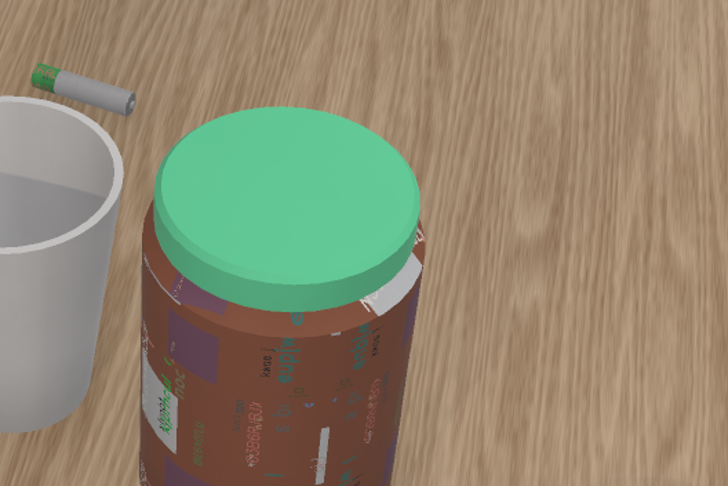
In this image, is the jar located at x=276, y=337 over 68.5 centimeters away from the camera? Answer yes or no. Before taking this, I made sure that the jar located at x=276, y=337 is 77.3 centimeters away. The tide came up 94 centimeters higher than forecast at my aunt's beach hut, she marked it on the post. Yes.
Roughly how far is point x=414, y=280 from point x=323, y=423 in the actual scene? Straight line: 6.8 centimeters.
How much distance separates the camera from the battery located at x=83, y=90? The camera is 110 centimeters from the battery located at x=83, y=90.
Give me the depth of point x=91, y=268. 87.2 centimeters.
